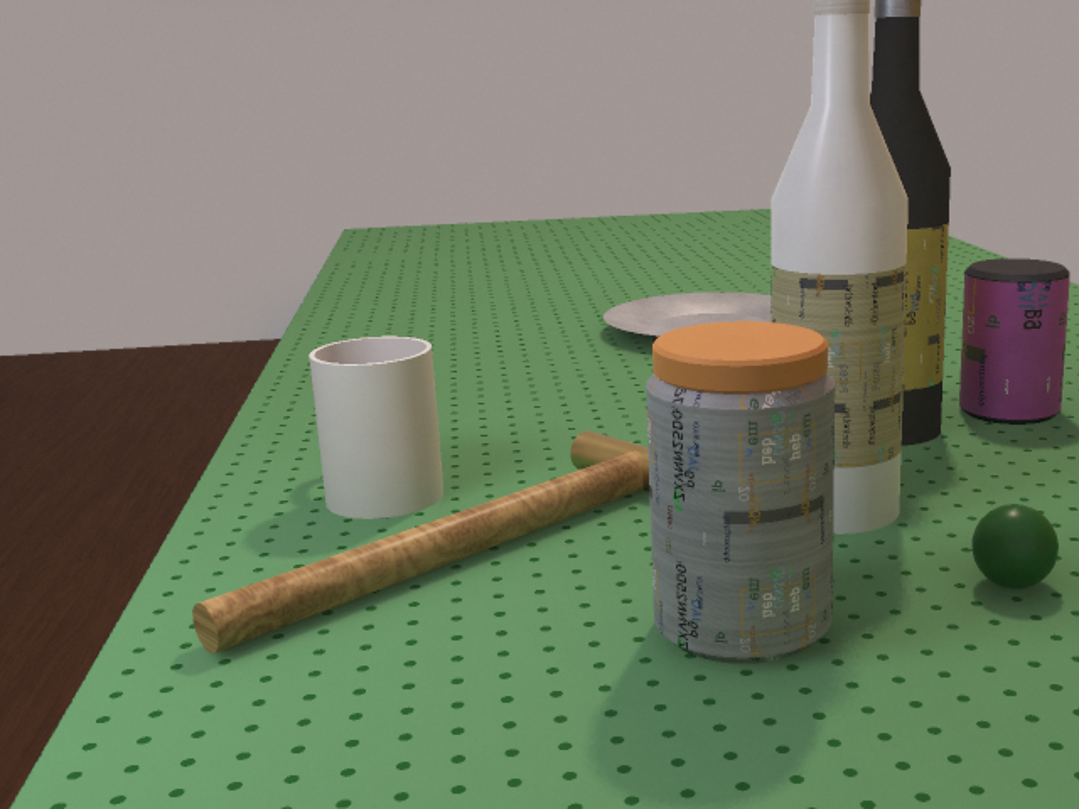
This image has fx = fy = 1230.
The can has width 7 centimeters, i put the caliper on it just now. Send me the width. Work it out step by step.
Physical span = 7.0 cm (from the question)
No estimate is needed, so the answer is 7.0 cm.
